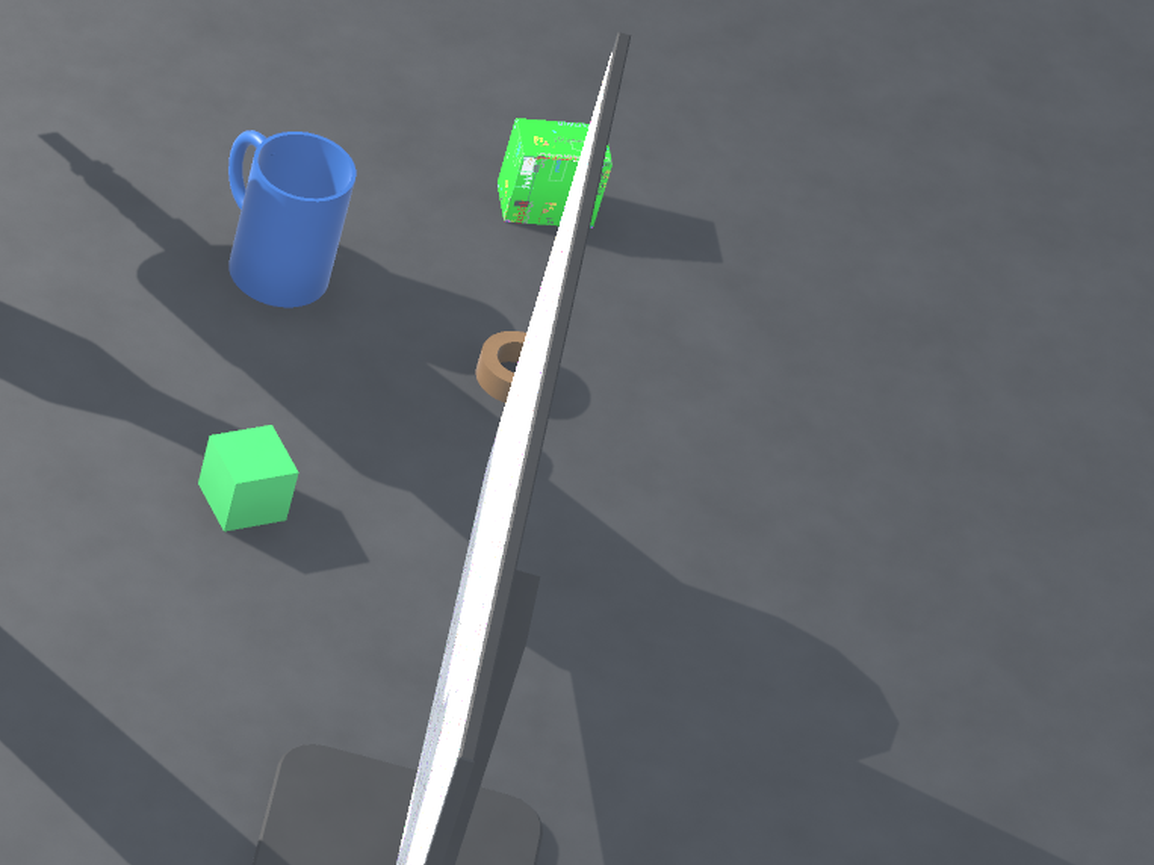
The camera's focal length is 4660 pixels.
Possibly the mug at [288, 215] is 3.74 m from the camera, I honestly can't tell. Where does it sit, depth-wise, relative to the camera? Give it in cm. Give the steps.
Actual size ~ 7.1 cm
Edge pixels: (239, 217), (343, 220)
Apparent size = sqrt((343 - 239)**2 + (220 - 217)**2) = 104 px
Distance = focal length * actual size / apparent size = 4660 * 7.1 / 104 = 318.1 cm
